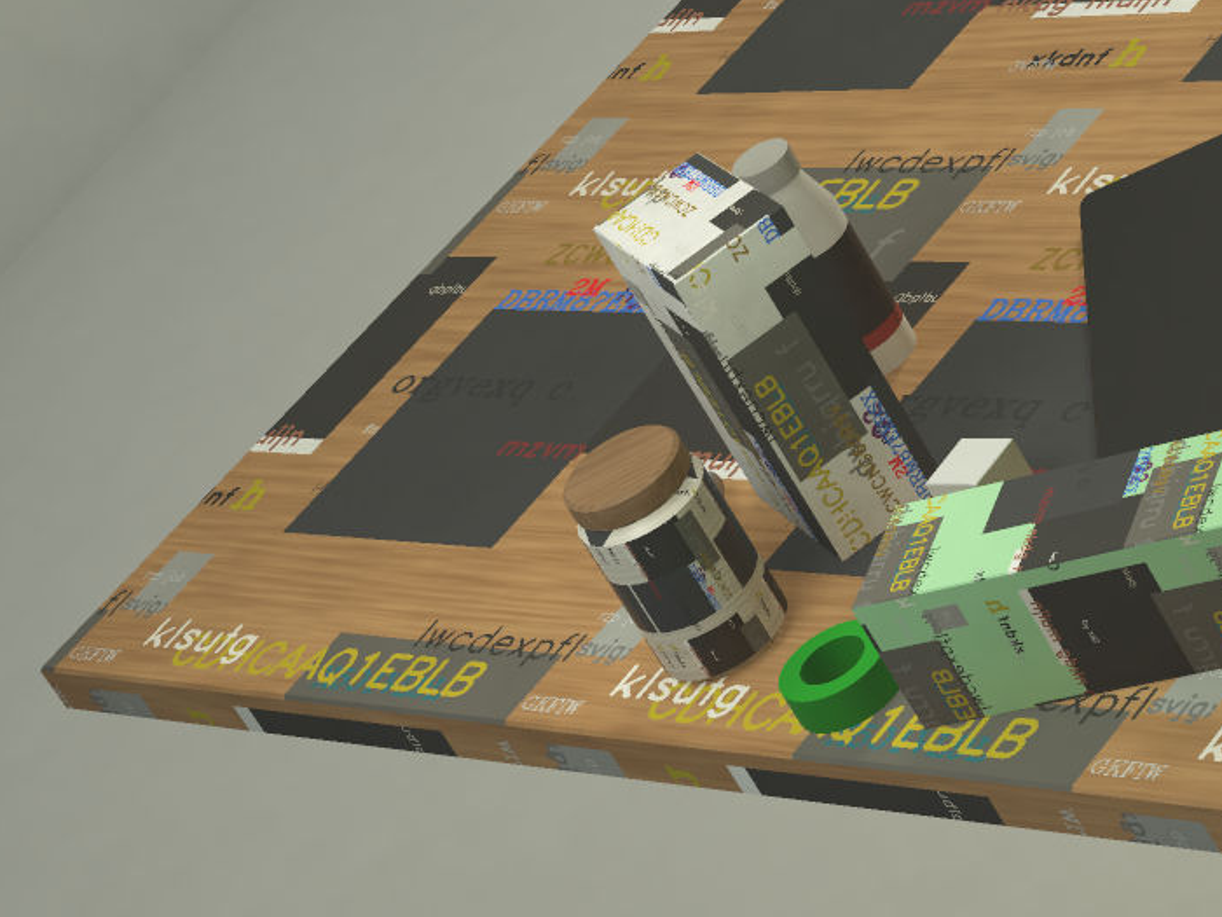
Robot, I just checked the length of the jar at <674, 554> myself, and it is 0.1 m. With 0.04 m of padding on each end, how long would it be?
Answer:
0.18 m
